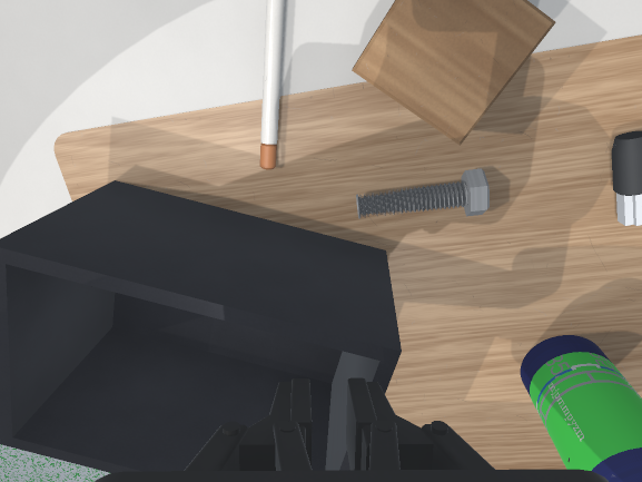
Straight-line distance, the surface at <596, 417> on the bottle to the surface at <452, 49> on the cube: 15.8 centimeters.
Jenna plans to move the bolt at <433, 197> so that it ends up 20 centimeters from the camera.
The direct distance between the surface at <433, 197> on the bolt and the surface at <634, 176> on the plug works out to 8.2 centimeters.
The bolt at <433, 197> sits 20.5 centimeters from the camera.
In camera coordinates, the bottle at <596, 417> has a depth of 19 centimeters.
